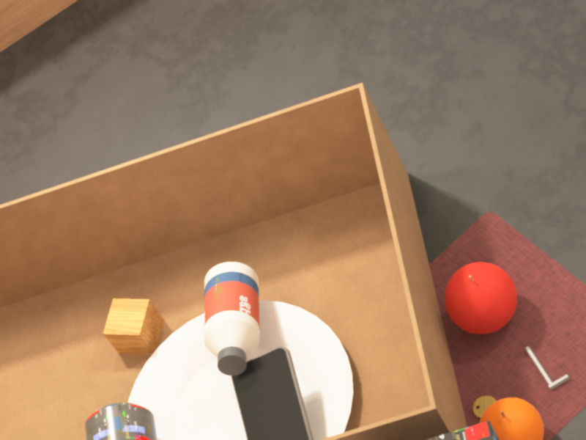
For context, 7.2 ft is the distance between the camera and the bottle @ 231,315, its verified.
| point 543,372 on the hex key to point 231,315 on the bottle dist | 1.1 ft |
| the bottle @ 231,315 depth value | 7.2 ft |
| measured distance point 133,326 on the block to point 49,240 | 0.5 ft |
